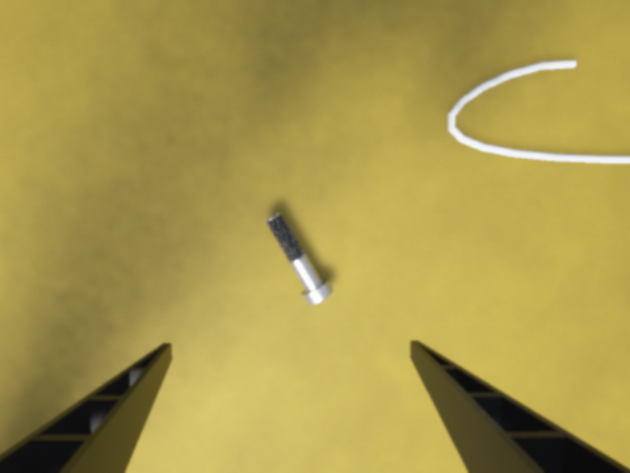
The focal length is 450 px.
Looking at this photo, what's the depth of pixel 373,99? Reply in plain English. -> The depth of pixel 373,99 is 27.6 cm.
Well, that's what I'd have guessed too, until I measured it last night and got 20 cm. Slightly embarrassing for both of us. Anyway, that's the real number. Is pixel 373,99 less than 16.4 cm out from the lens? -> Nope.
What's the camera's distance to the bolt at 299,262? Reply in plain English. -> Seen from the camera, the bolt at 299,262 lies at a depth of 19.7 cm.
